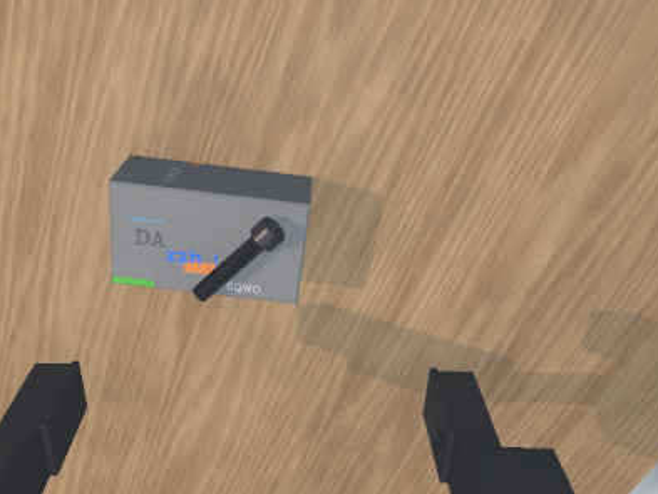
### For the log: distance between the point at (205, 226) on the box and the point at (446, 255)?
Roughly 8.7 cm

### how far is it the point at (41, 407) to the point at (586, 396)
Roughly 20.3 cm

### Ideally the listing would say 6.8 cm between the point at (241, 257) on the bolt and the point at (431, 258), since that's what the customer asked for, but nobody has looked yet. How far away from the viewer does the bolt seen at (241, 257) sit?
Roughly 18.4 cm

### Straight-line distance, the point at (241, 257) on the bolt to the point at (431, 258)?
Roughly 7.3 cm

